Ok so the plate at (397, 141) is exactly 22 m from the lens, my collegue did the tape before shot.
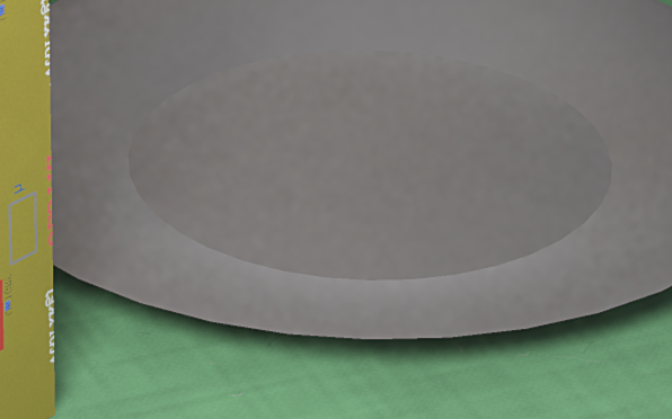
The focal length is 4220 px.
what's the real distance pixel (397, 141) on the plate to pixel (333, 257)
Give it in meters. approximately 0.072 m
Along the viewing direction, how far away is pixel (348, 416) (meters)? approximately 1.116 m
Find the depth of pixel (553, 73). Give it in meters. approximately 1.279 m
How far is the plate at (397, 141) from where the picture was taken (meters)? It looks closer to 1.244 m, so I'd double-check that 22 m.
